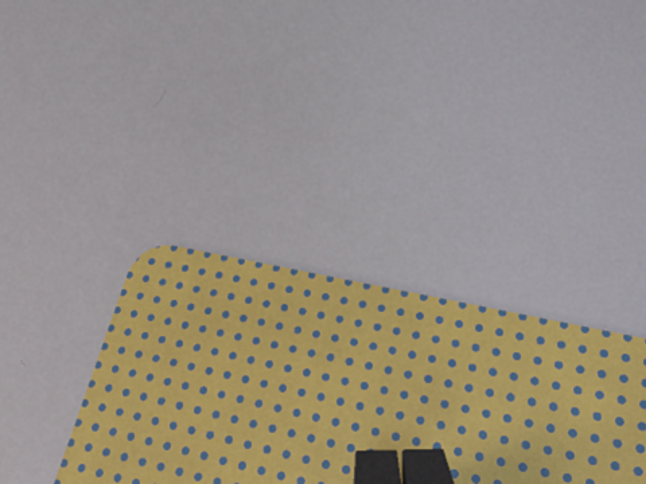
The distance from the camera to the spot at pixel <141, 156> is 30.4 cm.
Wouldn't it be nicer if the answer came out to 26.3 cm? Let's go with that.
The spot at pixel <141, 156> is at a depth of 30.4 cm.
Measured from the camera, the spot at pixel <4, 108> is 32.7 cm away.
